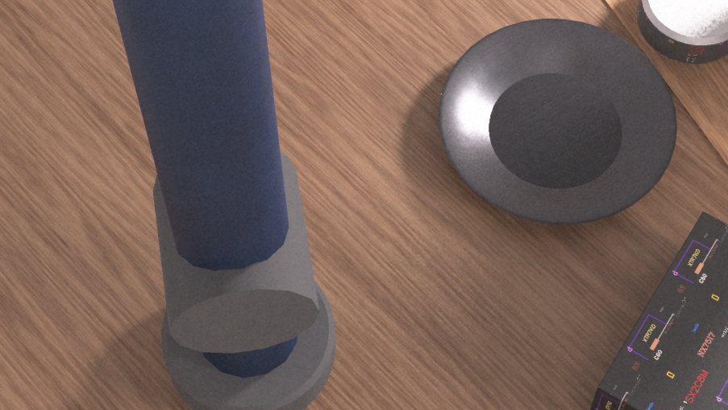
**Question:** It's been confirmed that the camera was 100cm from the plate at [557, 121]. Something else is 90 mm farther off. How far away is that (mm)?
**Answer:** 1090 mm.

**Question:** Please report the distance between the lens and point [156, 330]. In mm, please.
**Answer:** 941 mm.

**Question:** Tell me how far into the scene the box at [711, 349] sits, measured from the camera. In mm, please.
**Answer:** 881 mm.

